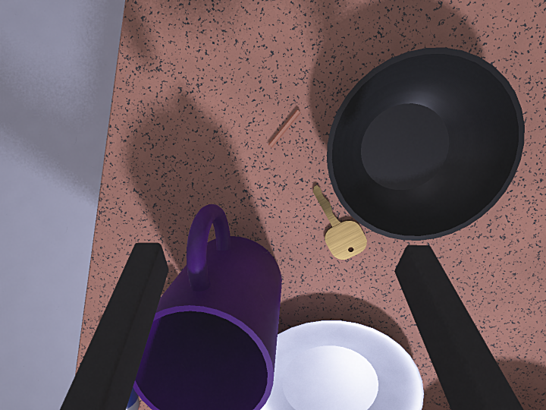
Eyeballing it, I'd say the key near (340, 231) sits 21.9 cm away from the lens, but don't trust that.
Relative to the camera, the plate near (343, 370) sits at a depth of 24.3 cm.
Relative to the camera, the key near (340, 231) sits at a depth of 21.4 cm.
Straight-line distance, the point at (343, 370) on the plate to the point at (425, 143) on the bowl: 18.7 cm.
